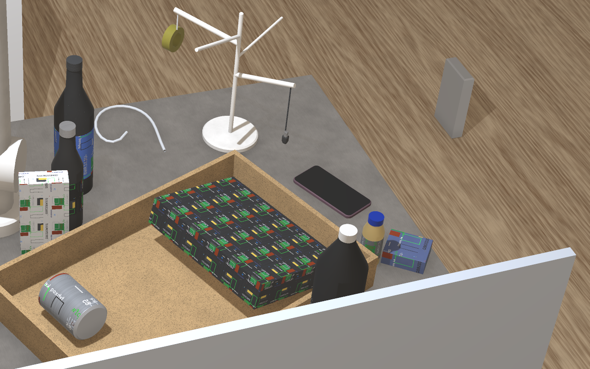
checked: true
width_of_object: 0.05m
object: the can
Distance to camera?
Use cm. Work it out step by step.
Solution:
Physical size ~ 5.0 cm (as stated)
Edges: (58, 321), (86, 290)
Apparent size = sqrt((86 - 58)**2 + (321 - 290)**2) = 42 px
Focal length ~ 1430 px
Distance = focal length * physical size / apparent size = 1430 * 5.0 / 42 = 170.2 cm
